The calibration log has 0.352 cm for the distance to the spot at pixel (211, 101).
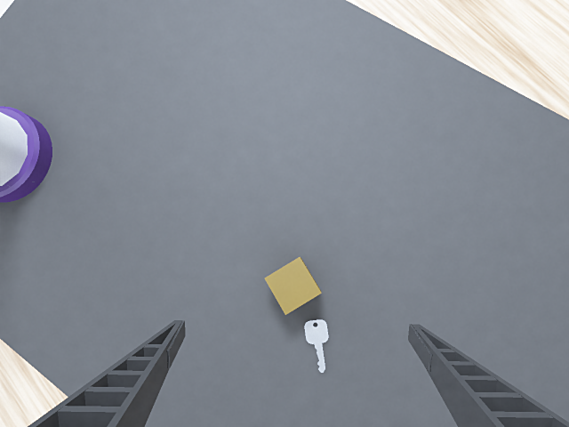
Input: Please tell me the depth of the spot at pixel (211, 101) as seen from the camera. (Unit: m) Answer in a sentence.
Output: Roughly 0.352 m. The 0.352 cm figure must have the wrong number or unit.
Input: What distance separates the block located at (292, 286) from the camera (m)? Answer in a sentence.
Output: That's 0.287 m.
